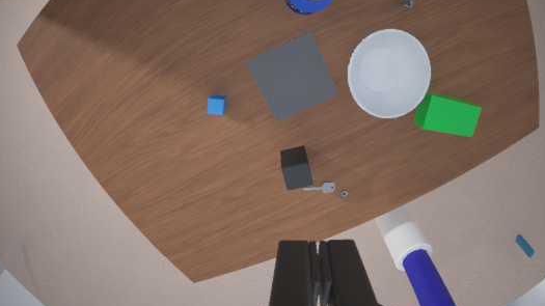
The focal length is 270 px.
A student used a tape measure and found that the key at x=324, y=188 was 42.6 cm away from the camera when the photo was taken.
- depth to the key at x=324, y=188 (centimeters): 42.6
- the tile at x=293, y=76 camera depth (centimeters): 34.7
